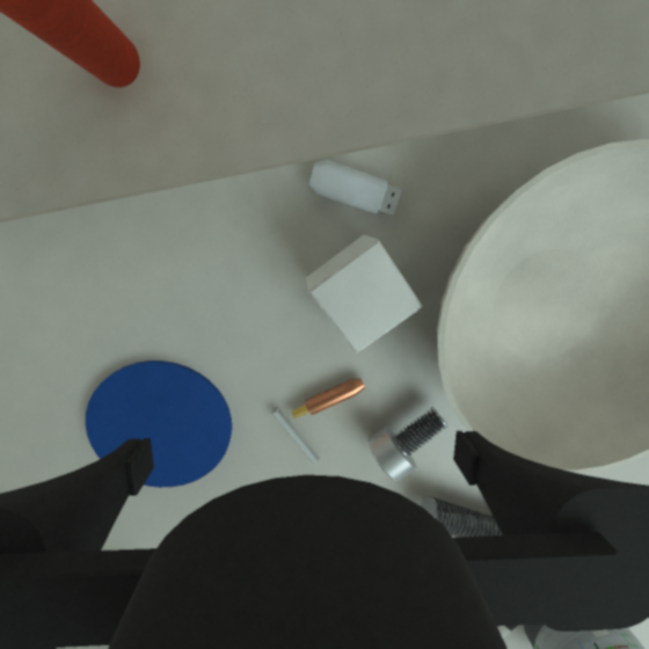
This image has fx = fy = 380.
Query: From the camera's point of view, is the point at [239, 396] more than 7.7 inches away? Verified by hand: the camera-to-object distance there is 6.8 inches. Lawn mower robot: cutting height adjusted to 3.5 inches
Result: no
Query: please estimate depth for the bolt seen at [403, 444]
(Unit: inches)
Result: 6.6 inches
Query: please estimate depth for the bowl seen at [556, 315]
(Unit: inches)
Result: 6.7 inches
